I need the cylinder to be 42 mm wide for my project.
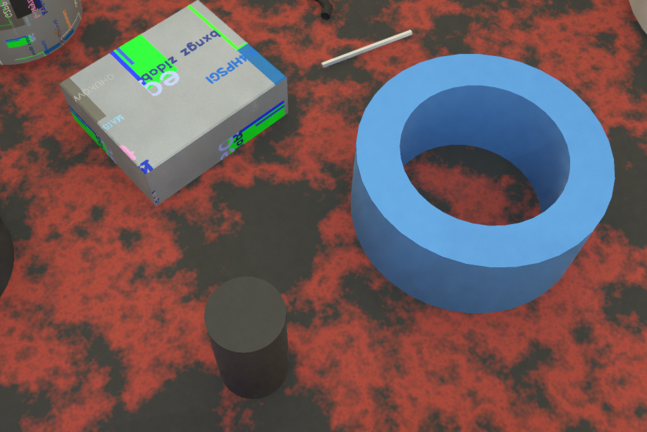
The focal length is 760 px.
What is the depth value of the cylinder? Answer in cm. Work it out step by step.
Physical size ≈ 3.0 cm
Endpoints: (209, 340), (287, 335)
Size in pixels = √((287 - 209)² + (340 - 335)²) = 78 px
Distance = focal length × physical size / size in pixels = 760 × 3.0 / 78 = 29.2 cm
